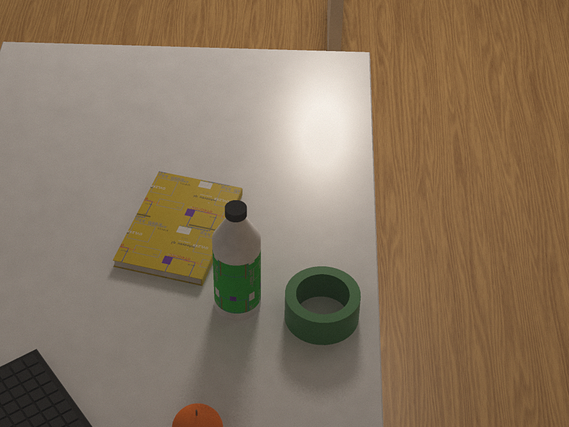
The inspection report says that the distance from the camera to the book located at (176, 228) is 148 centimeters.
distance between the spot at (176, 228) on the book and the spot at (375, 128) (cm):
104
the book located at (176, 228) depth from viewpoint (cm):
148
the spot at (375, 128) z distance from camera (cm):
245
